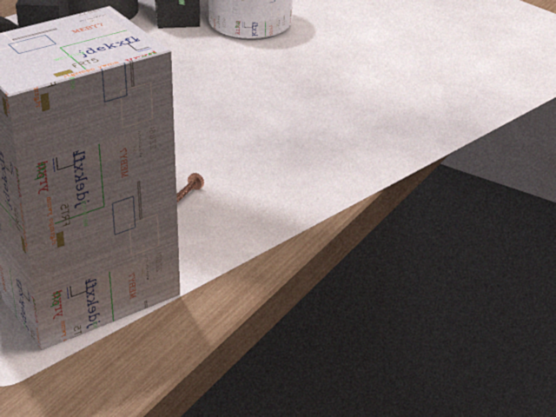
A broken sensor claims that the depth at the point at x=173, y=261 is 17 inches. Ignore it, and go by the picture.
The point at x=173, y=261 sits 26 inches from the camera.
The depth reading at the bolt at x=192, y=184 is 30 inches.
